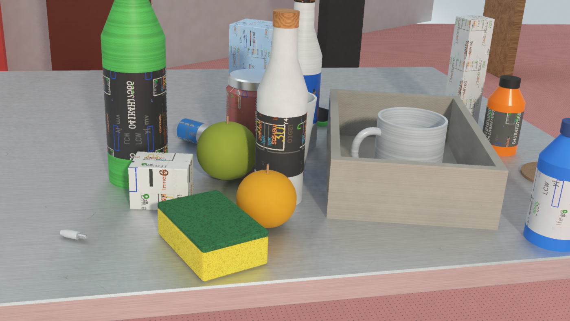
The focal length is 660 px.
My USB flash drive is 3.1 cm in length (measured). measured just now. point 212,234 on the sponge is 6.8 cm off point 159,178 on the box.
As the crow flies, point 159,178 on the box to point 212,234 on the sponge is 6.8 cm.
